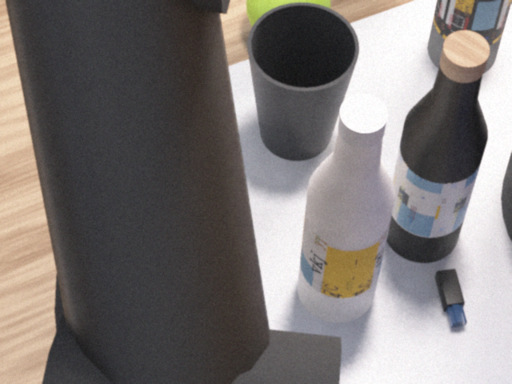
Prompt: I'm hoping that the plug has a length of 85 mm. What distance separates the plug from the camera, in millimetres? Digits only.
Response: 1036

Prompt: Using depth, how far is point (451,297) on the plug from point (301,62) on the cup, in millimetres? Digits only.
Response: 225

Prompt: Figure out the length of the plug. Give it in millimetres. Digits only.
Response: 47

